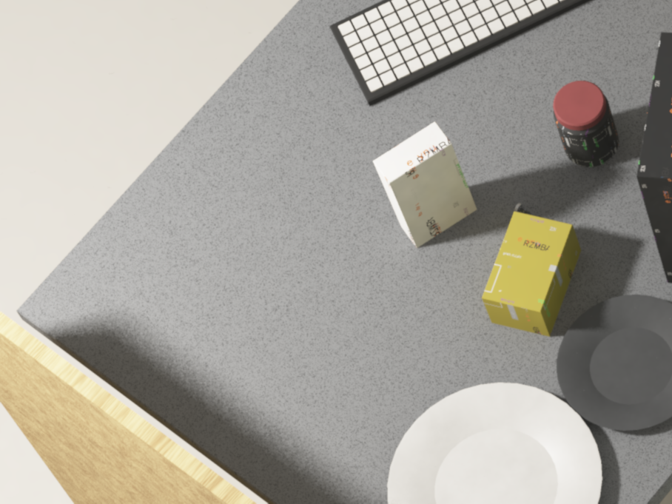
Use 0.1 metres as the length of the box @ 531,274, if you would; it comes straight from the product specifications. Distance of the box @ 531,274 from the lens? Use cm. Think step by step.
Real size ≈ 10.0 cm (your figure)
Edges: (512, 327), (551, 219)
Size in pixels = sqrt((551 - 512)^2 + (327 - 219)^2) = 115 px
Focal length ≈ 3370 px
Depth = focal length * real size / size in pixels = 3370 * 10.0 / 115 = 293.0 cm
